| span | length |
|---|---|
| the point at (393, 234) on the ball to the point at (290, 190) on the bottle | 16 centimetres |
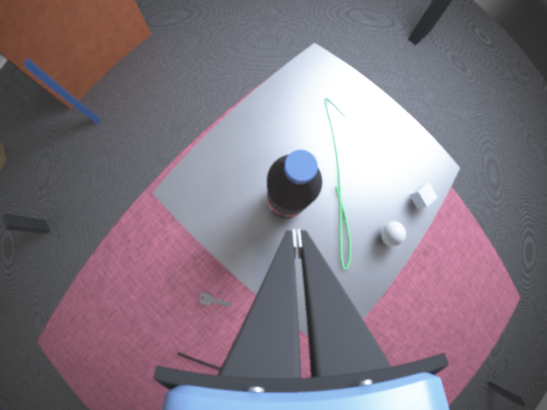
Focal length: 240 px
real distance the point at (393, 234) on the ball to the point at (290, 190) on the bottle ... 16 centimetres.
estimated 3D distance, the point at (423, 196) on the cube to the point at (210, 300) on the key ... 30 centimetres.
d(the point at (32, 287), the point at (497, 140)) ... 288 centimetres.
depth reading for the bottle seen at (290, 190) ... 18 centimetres.
